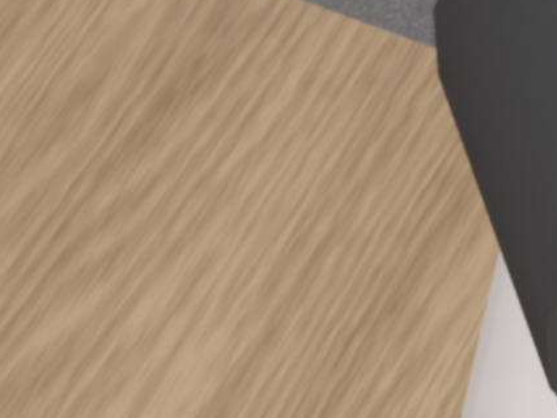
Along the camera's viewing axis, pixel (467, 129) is 0.678 m out.
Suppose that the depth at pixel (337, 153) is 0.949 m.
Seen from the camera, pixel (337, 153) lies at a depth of 0.949 m.
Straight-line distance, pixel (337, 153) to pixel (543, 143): 0.307 m.
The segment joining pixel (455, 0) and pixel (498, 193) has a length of 0.041 m.
